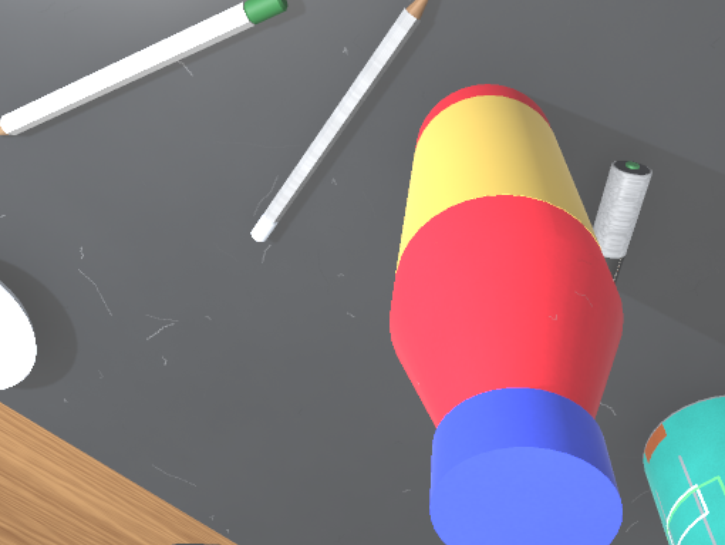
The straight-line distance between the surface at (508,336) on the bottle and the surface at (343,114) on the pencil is 14.1 centimetres.
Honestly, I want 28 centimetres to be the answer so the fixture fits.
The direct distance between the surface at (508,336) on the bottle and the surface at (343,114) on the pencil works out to 14.1 centimetres.
